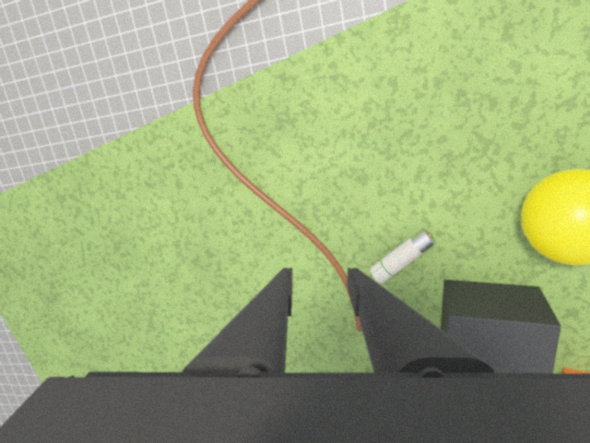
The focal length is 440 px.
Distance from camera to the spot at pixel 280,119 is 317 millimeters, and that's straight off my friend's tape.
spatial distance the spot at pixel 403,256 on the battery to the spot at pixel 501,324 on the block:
76 millimeters.
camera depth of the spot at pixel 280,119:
317 millimeters.
